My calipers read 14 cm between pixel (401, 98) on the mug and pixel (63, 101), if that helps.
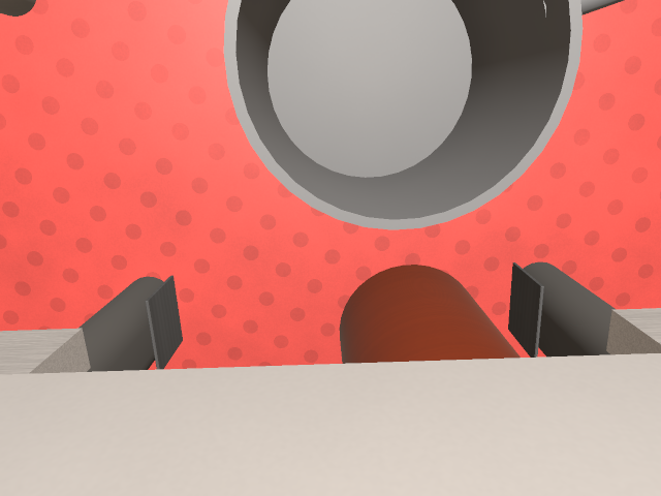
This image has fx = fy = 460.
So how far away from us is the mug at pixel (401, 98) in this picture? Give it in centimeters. 19 cm.
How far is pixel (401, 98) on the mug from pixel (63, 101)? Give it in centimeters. 14 cm.
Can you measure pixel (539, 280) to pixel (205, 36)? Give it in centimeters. 15.5 cm.
